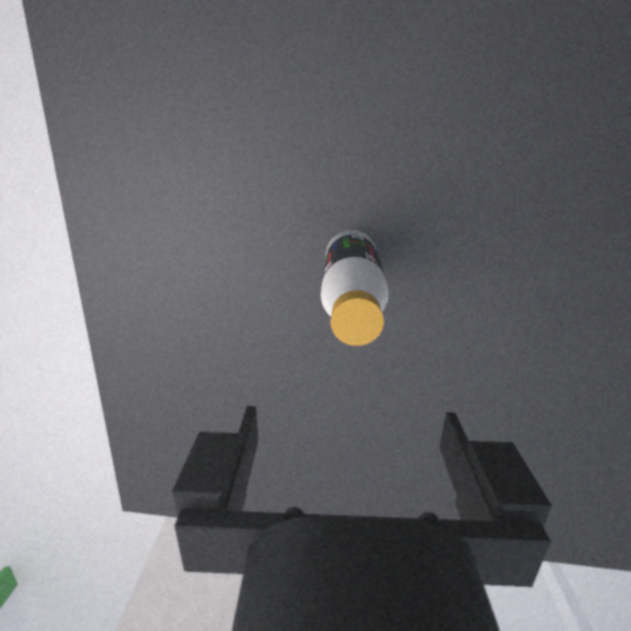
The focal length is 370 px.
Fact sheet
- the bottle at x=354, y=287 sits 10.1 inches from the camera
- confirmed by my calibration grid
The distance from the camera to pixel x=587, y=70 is 12 inches.
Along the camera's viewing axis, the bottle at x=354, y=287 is 10.1 inches out.
